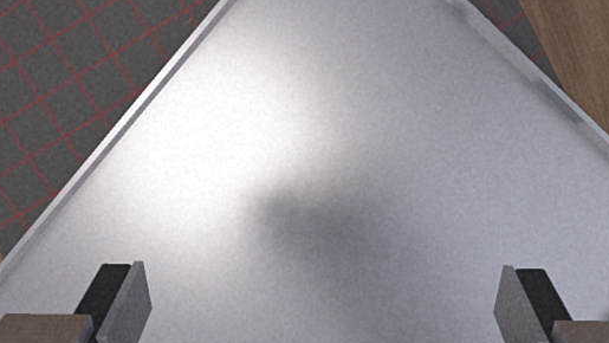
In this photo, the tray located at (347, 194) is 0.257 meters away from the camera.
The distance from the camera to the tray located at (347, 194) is 0.257 meters.
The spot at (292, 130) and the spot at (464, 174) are 0.085 meters apart.
